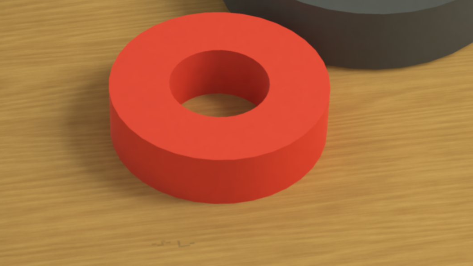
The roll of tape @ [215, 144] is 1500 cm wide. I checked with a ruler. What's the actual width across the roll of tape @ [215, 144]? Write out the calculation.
1500 cm can't be right, so I'll go by the picture.
Distance from the camera: about 58.9 cm
Endpoints: (109, 108), (328, 108)
Size in the image = 328 - 109 = 219 px
Focal length: about 1890 px
True size = distance from the camera * size in the image / focal length = 58.9 * 219 / 1890 = 6.8 cm
